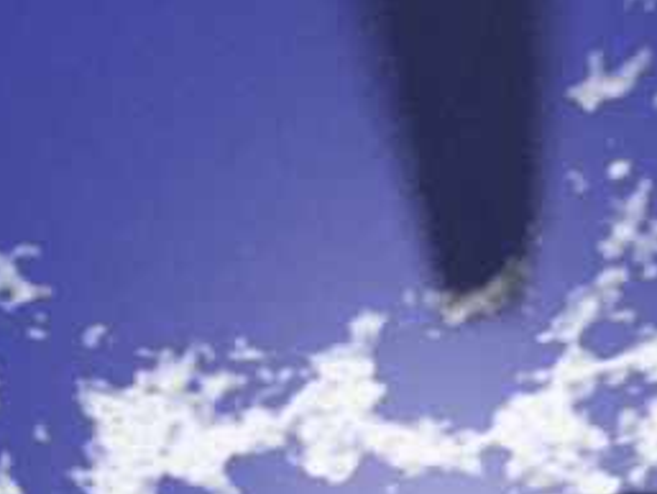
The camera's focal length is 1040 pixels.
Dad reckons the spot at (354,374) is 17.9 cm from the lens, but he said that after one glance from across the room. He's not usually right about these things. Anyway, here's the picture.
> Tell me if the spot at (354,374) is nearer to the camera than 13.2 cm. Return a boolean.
True
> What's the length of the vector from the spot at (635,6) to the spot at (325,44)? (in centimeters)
2.6 cm
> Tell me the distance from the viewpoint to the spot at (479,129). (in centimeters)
9.3 cm
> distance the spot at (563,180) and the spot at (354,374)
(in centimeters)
2.8 cm
